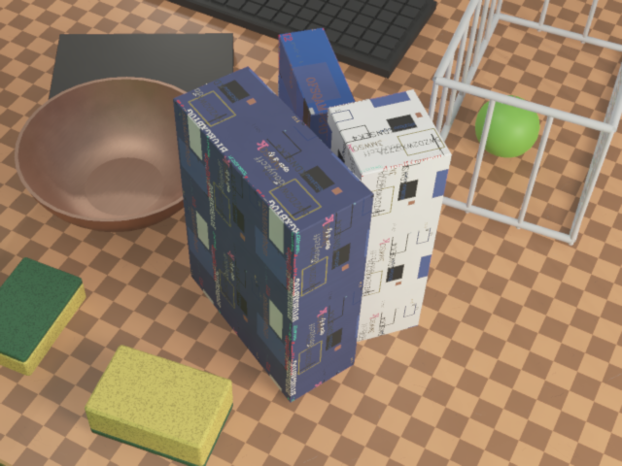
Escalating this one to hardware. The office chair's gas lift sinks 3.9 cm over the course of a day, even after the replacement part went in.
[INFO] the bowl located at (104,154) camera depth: 95 cm
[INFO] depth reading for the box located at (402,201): 71 cm
